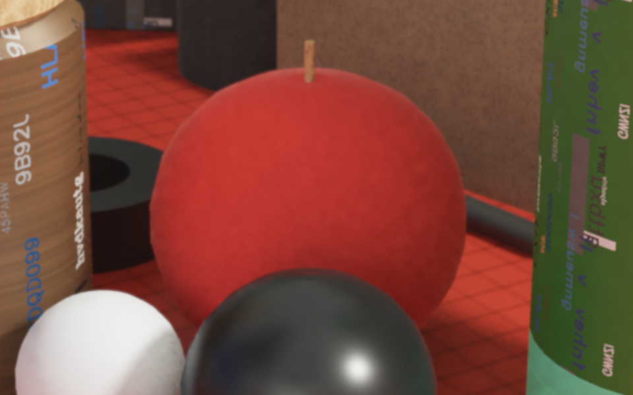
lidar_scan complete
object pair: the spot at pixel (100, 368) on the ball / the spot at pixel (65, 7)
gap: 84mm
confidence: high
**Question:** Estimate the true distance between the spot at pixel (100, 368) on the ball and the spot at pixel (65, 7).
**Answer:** 84mm

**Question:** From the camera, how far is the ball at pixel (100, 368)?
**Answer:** 454mm

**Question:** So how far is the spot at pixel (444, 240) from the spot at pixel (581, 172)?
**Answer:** 81mm

